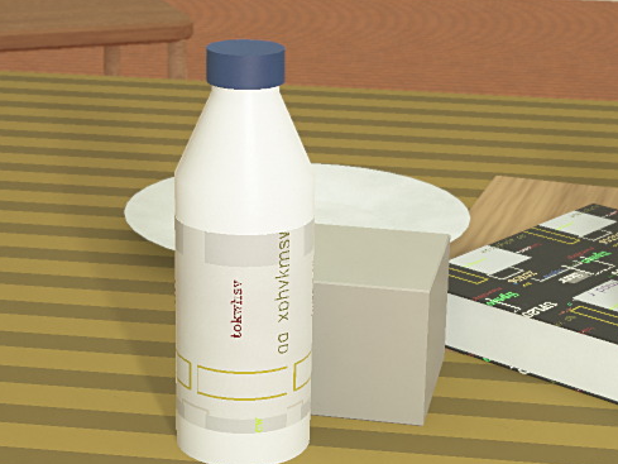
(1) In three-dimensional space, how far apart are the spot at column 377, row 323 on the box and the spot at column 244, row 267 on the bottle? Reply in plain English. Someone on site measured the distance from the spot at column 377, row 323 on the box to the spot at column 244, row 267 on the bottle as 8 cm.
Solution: Measured point to point, the spot at column 377, row 323 on the box and the spot at column 244, row 267 on the bottle are 8 cm apart.
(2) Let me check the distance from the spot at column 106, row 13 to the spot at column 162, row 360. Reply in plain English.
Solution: Going straight from the spot at column 106, row 13 to the spot at column 162, row 360 covers 166.7 cm.
